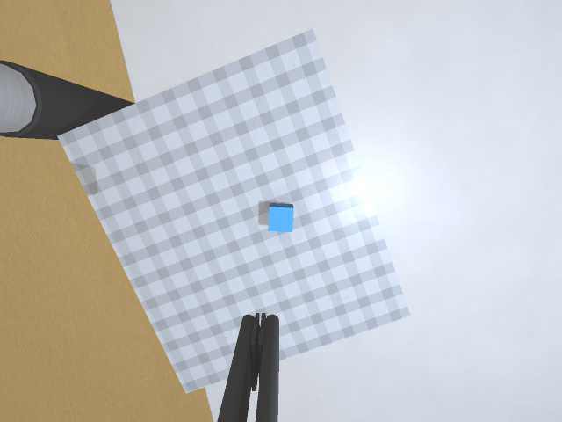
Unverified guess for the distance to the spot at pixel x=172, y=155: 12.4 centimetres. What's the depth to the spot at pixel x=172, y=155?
41.8 centimetres
